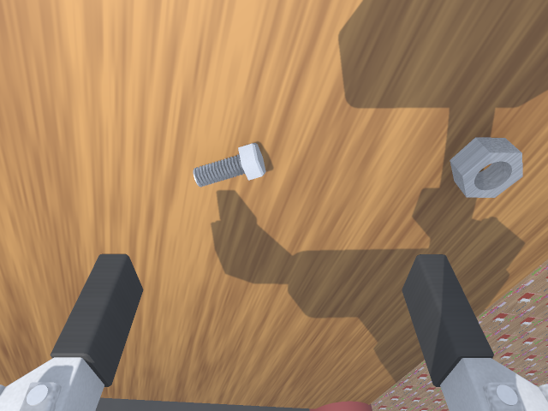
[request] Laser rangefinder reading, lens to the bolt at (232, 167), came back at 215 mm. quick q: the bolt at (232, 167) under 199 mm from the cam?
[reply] No.
